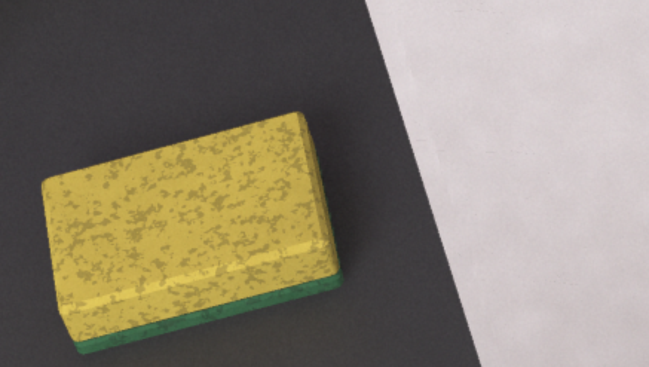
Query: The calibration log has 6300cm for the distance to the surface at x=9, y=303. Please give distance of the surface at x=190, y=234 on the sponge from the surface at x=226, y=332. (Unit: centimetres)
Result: 3.3cm
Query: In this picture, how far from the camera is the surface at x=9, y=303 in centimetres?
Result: 6300cm can't be right. It looks like about 120.4cm.
